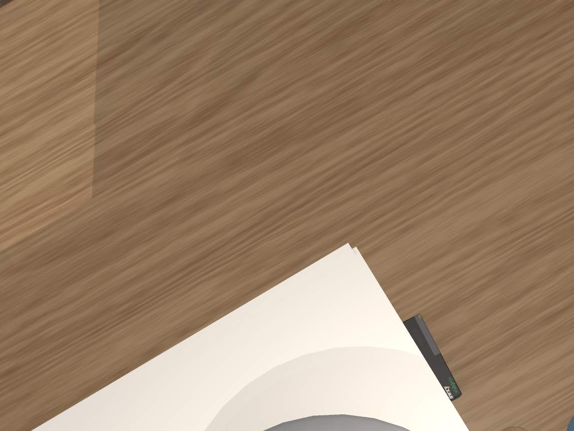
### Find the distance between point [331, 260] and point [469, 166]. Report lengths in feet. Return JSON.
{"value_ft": 1.8}

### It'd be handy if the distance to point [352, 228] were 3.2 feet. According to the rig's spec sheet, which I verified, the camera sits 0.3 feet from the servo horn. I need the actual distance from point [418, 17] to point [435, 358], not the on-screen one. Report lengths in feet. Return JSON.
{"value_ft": 1.1}

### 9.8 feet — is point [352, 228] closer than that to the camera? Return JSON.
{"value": true}

